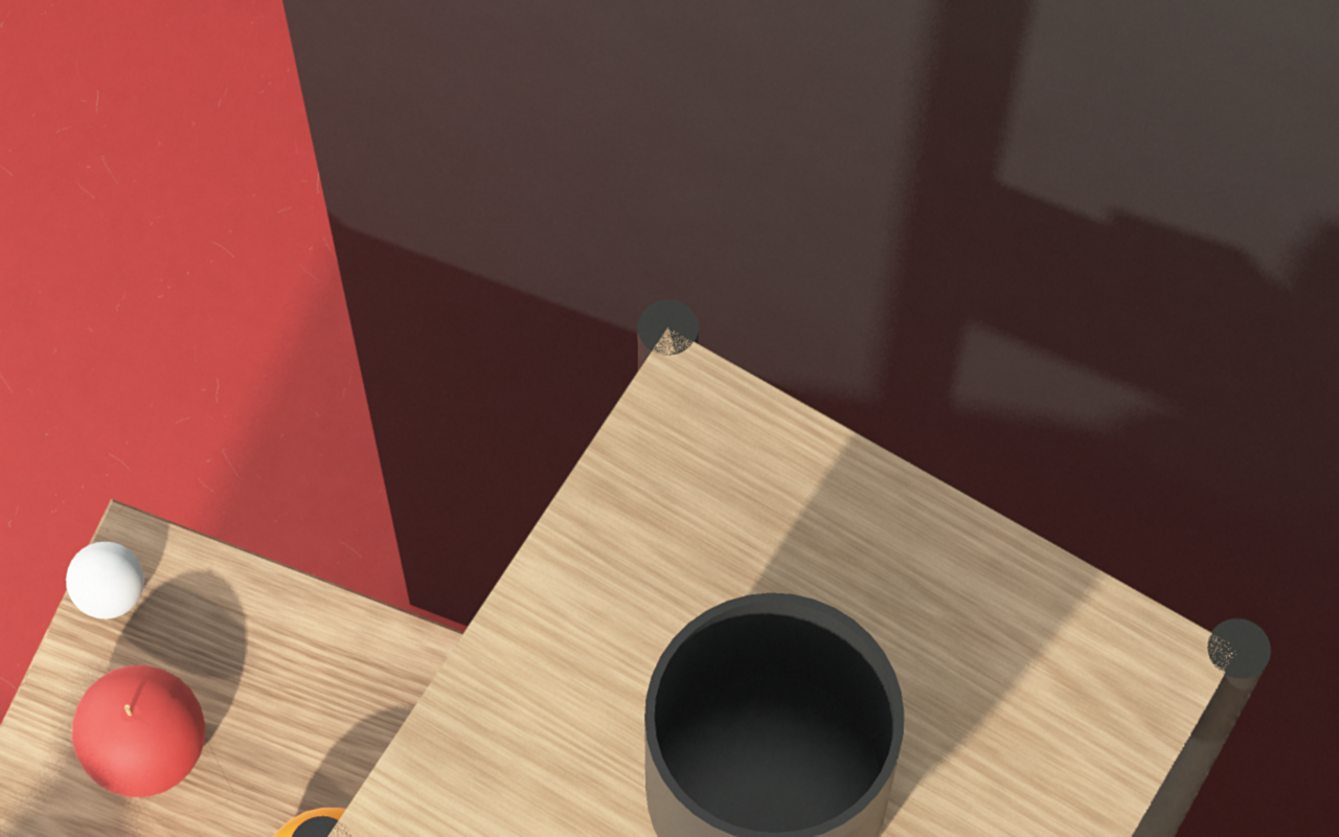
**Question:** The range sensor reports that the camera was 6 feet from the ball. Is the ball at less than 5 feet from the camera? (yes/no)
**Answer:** no

